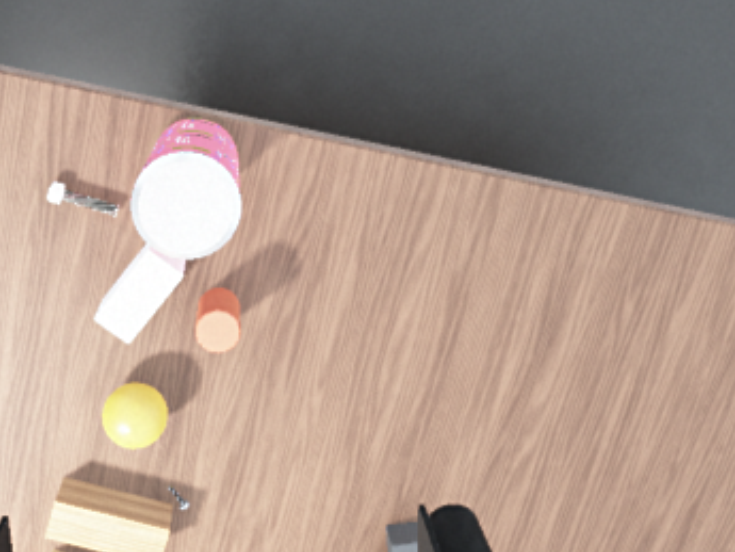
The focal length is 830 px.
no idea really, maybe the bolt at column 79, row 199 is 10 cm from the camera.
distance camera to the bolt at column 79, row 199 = 50.4 cm
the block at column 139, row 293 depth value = 50 cm
